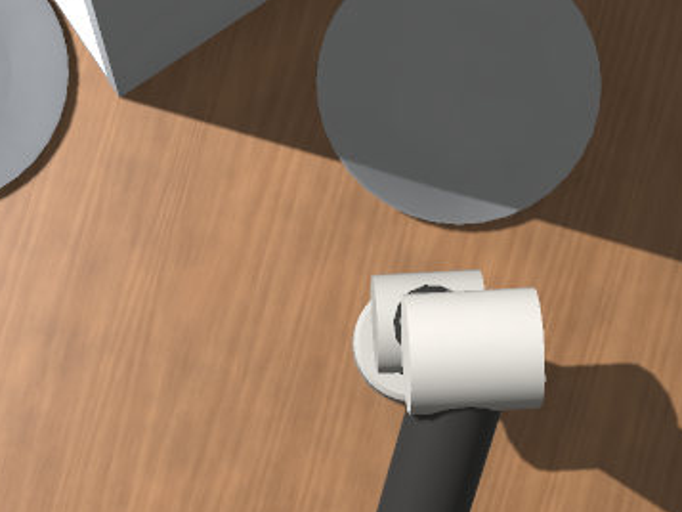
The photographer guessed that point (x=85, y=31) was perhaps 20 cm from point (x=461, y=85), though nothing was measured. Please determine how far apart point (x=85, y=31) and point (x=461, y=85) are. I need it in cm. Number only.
31

